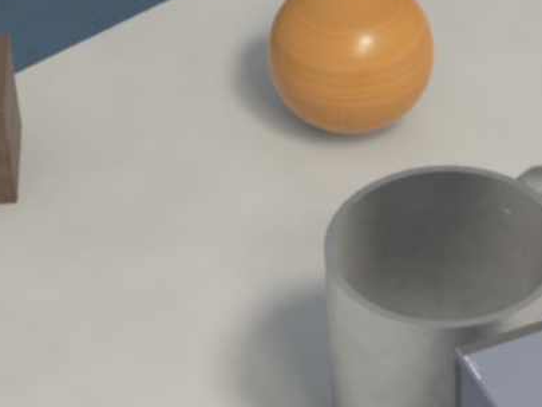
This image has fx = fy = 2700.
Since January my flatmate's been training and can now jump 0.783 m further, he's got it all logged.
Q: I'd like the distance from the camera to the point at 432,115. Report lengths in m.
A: Estimated at 1.03 m.
